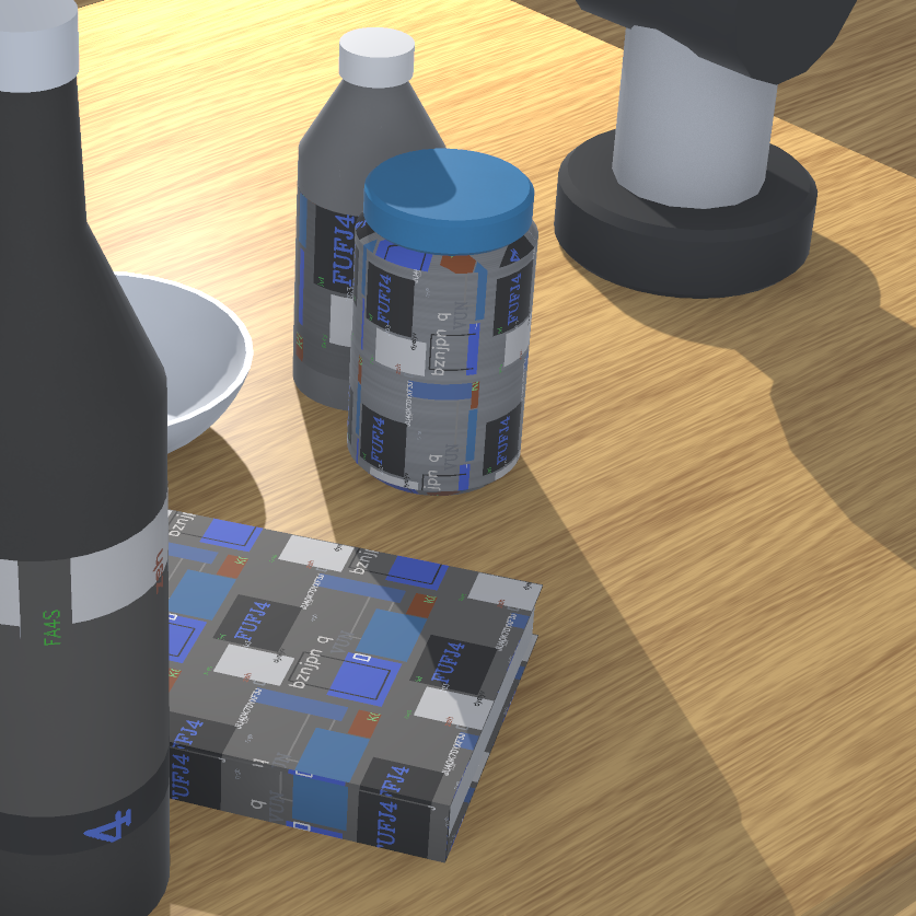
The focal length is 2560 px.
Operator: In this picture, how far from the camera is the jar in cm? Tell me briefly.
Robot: Depth: 97.6 cm.
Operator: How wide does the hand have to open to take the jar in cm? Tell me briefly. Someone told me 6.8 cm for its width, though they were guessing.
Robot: Around 6.9 cm across.
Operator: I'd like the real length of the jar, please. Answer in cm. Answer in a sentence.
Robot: It comes to about 13.7 cm.
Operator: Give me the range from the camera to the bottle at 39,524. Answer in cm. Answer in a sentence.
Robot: I'd estimate 71.9 cm.
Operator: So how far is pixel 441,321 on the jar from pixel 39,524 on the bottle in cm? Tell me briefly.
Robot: Looks like 29.9 cm.
